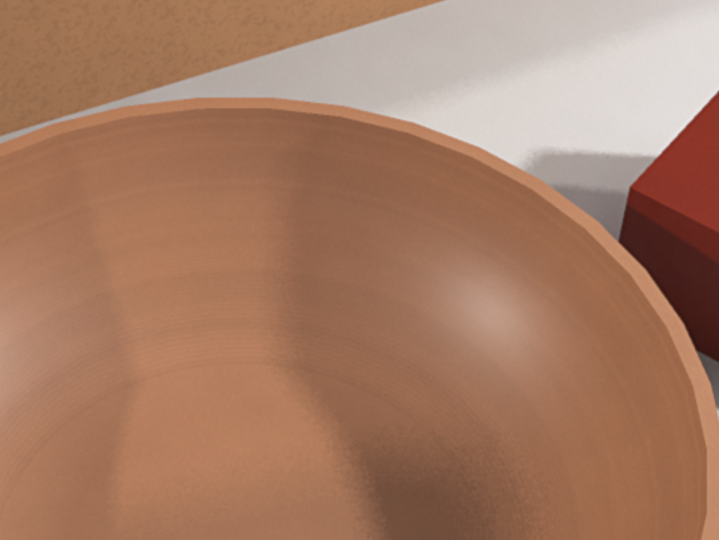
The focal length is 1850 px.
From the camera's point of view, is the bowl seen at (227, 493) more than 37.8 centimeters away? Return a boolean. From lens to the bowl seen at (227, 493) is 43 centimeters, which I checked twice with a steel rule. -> True
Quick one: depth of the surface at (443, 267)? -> 45.3 centimeters
